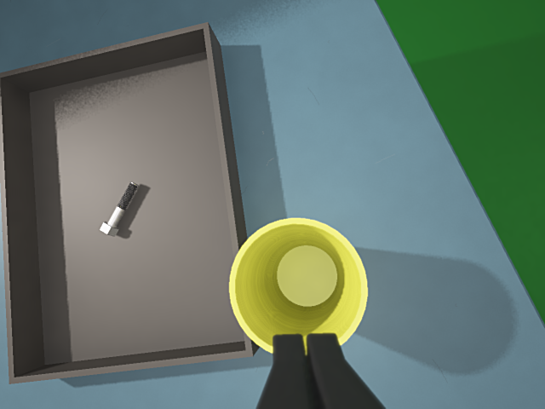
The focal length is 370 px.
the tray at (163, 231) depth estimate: 29.8 centimeters
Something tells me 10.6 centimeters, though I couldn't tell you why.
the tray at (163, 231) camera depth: 29.8 centimeters
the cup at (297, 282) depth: 27.6 centimeters
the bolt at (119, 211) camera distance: 29.6 centimeters
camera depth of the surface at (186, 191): 29.9 centimeters
